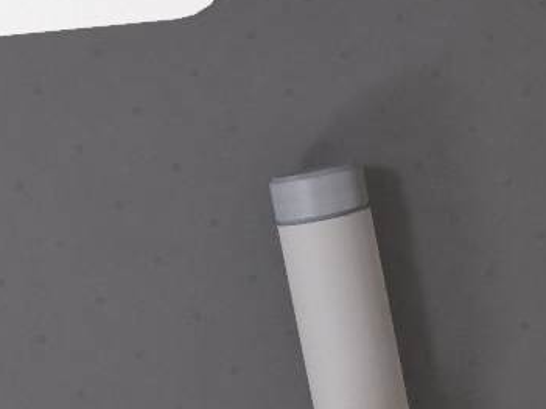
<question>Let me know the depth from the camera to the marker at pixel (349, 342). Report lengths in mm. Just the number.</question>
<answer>162</answer>
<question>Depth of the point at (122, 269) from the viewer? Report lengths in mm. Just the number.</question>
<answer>180</answer>
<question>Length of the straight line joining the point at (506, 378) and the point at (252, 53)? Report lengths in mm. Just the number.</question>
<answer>85</answer>
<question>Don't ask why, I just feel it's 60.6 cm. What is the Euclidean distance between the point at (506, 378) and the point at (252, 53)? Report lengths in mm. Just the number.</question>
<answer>85</answer>
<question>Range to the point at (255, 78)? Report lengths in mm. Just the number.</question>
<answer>176</answer>
